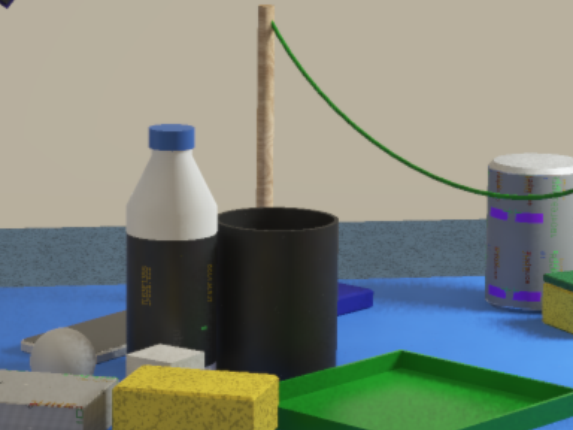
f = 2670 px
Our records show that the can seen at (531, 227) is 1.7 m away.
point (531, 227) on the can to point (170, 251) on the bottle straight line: 0.3 m
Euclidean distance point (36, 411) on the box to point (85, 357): 0.1 m
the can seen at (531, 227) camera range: 1.7 m
